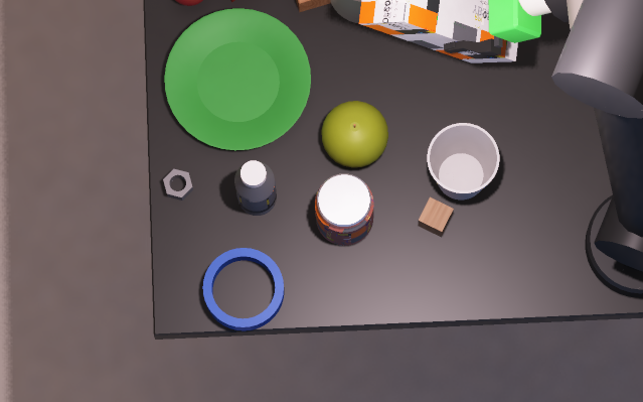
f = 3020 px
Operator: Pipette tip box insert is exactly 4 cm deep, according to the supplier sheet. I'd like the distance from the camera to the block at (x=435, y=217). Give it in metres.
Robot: 3.63
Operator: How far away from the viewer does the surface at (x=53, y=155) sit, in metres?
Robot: 4.54
